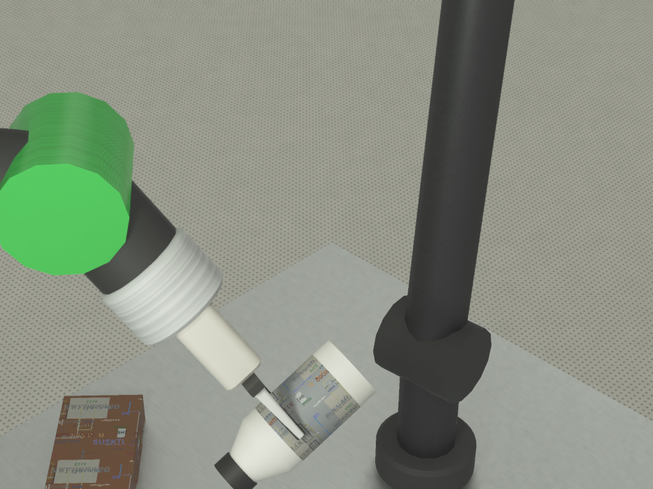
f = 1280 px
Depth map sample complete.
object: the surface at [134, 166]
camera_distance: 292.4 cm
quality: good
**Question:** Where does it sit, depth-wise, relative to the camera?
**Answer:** 292.4 cm

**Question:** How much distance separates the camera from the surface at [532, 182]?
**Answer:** Approximately 287.8 cm

